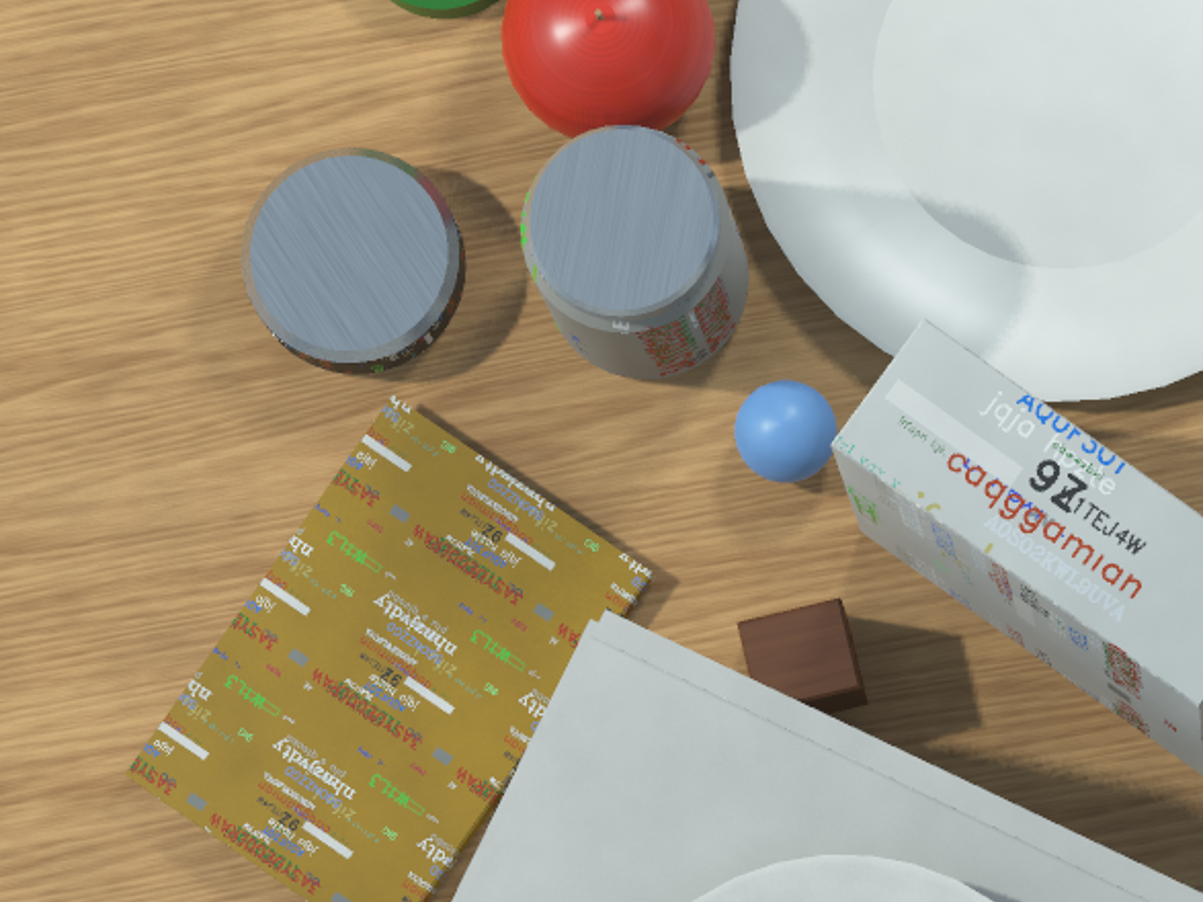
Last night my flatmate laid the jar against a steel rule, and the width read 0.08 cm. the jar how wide 0.08 cm can't be right. It looks like about 0.08 metres.
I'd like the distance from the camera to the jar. 3.22 metres
